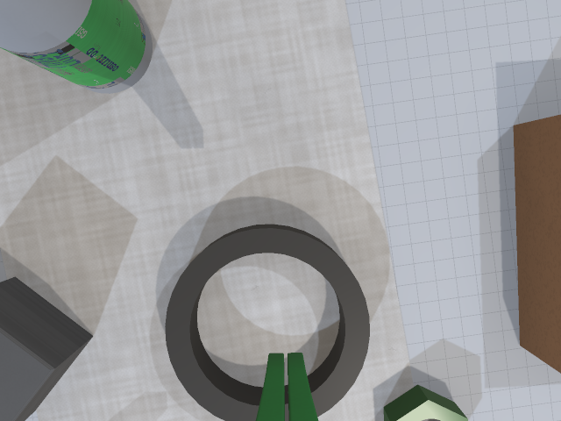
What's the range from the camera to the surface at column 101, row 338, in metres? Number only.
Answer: 0.284
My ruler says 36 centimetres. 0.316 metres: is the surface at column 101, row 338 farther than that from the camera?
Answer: yep
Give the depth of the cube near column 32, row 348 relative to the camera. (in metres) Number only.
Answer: 0.298
